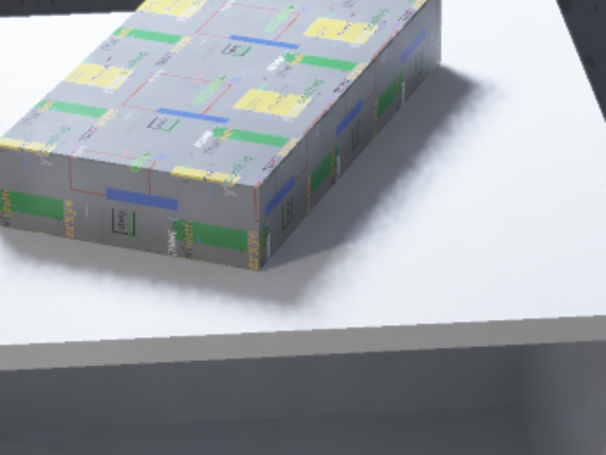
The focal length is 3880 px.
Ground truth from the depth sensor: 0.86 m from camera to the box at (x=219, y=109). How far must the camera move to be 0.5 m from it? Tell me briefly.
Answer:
That comes to 0.36 m.
